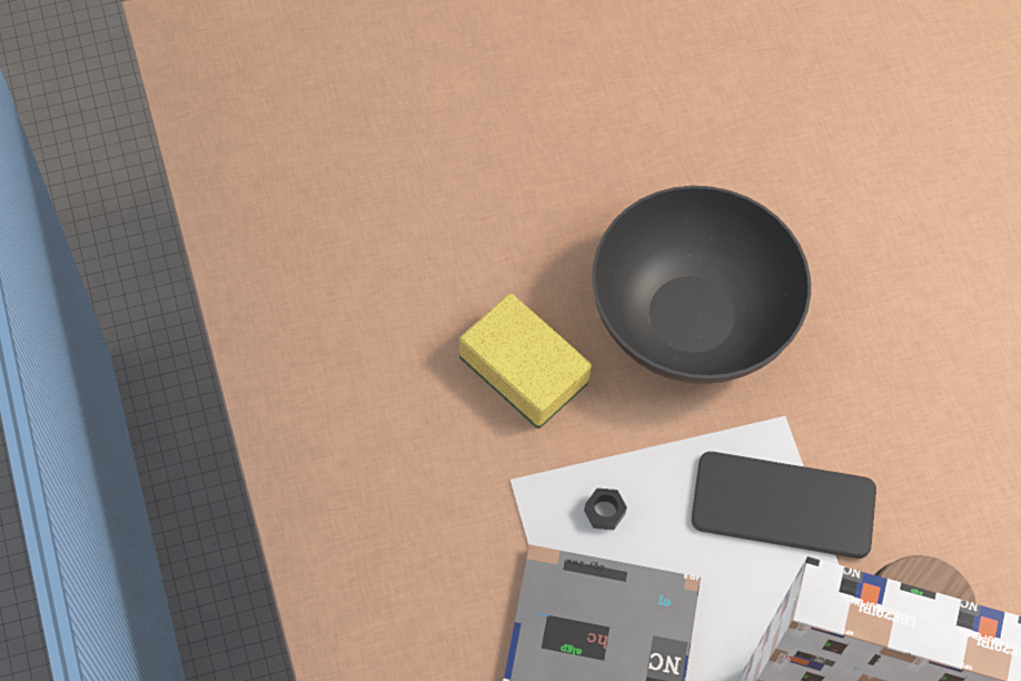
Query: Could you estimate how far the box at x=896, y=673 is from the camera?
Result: 1.26 m.
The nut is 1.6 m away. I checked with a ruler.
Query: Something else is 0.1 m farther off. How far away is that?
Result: 1.7 m.
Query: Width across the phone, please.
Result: 0.08 m.
